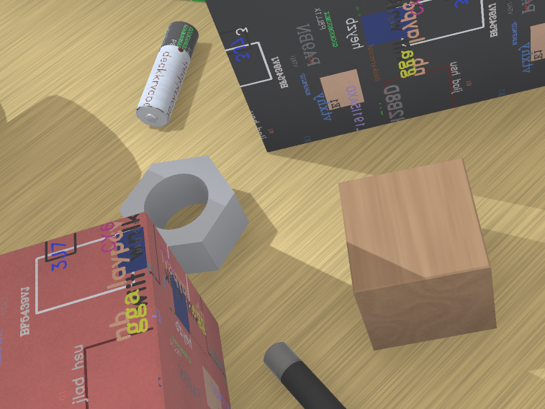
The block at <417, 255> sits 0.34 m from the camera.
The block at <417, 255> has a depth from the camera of 0.34 m.
